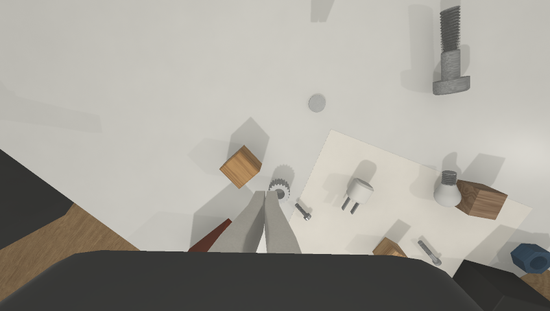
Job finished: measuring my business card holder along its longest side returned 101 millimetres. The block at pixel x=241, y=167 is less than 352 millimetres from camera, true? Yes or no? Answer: yes
